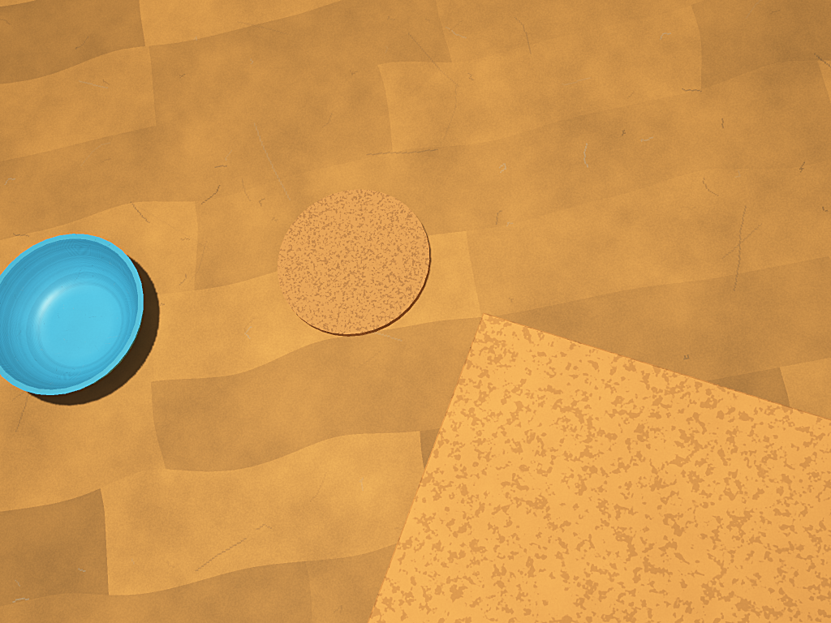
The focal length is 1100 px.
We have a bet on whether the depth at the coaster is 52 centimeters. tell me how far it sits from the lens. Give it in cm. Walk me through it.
Physical size ≈ 8.5 cm
Edge pixels: (299, 317), (408, 208)
Apparent size = √((408 − 299)² + (317 − 208)²) = 154 px
Distance = focal length × physical size ÷ apparent size = 1100 × 8.5 ÷ 154 = 60.7 cm
